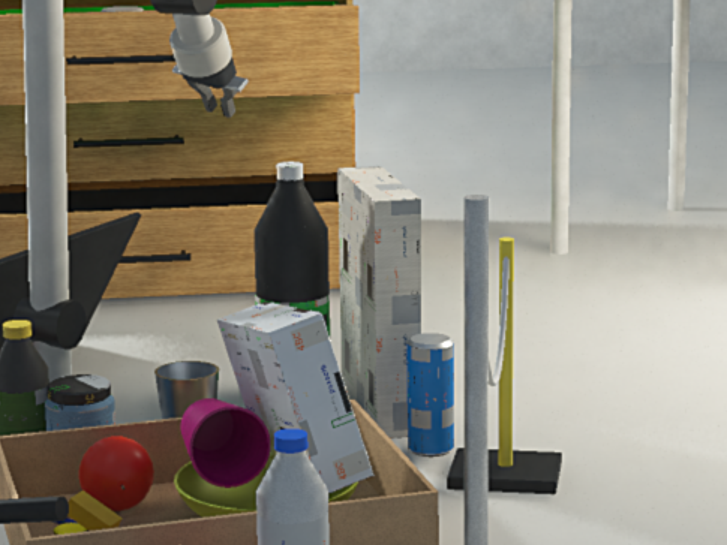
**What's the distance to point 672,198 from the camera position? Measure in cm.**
338 cm.

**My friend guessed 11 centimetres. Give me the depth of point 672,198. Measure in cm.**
338 cm.

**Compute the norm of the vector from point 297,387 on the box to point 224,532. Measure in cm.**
16 cm.

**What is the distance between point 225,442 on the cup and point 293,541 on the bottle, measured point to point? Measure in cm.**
37 cm.

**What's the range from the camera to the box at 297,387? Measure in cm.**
188 cm.

